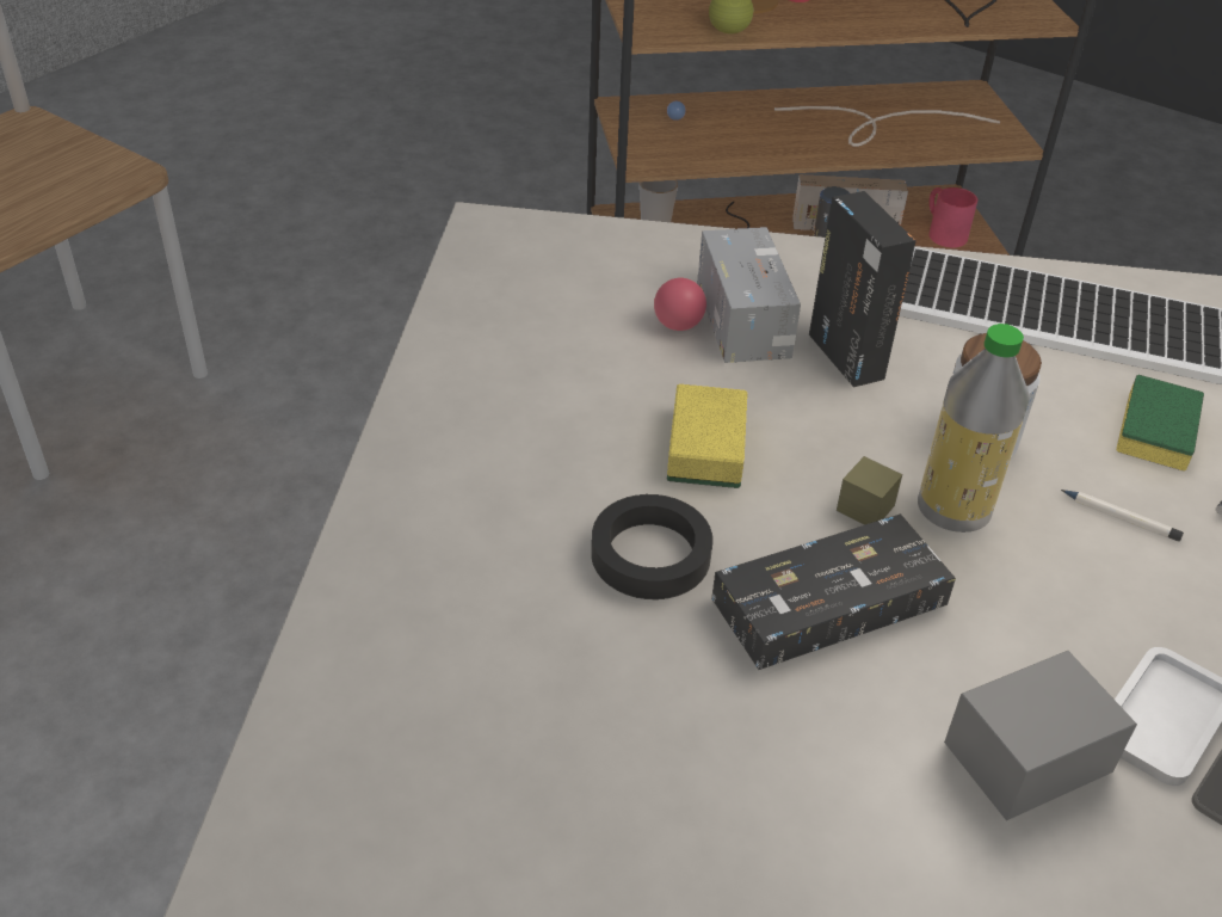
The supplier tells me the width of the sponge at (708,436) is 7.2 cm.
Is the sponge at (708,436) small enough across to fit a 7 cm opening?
no
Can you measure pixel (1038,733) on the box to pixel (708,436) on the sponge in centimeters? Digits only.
43.9
